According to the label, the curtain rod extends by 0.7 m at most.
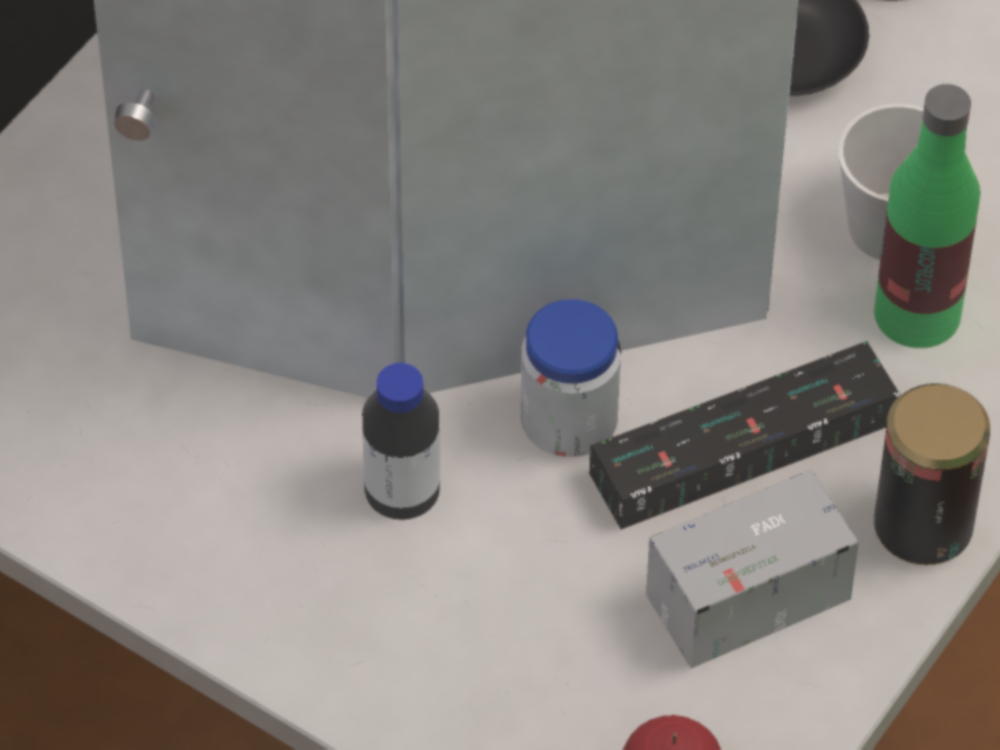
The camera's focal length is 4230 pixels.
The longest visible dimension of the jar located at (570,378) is 0.11 m.
